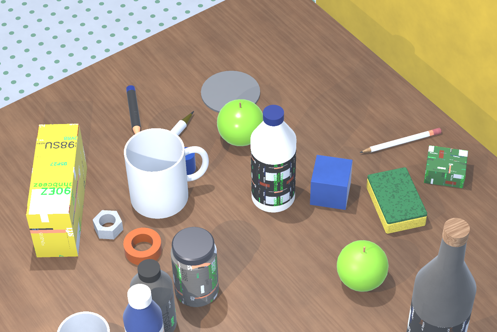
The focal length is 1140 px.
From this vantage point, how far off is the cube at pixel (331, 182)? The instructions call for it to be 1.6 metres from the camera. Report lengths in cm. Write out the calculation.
Physical size ≈ 5.8 cm
Edges: (311, 179), (350, 185)
Size in pixels = √((350 - 311)² + (185 - 179)²) = 39 px
Depth = focal length × physical size / size in pixels = 1140 × 5.8 / 39 = 169.5 cm
